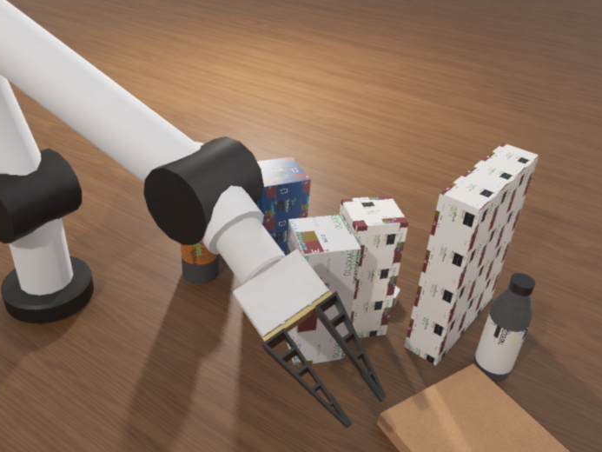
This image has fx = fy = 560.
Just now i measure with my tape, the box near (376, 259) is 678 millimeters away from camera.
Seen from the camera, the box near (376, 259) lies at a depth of 678 millimeters.
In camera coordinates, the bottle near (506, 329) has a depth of 659 millimeters.
